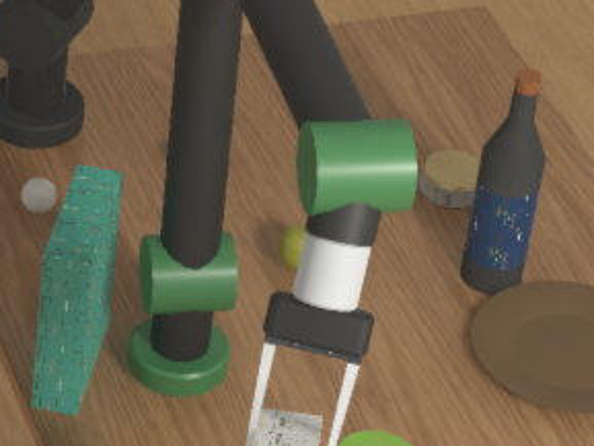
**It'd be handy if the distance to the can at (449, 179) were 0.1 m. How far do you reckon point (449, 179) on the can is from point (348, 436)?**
0.48 m

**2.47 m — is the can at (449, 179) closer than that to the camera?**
No

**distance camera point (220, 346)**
3.46 m

